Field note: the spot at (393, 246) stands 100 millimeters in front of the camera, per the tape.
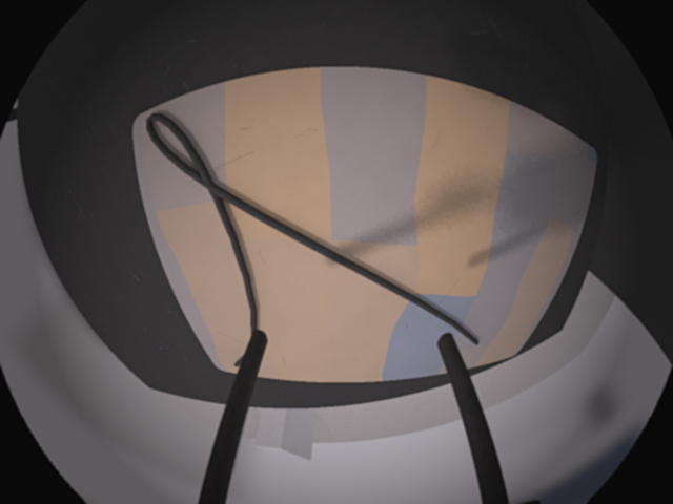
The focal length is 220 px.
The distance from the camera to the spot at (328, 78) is 66 millimeters.
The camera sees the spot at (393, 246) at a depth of 100 millimeters.
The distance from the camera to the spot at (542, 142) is 69 millimeters.
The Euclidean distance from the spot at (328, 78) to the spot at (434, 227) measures 79 millimeters.
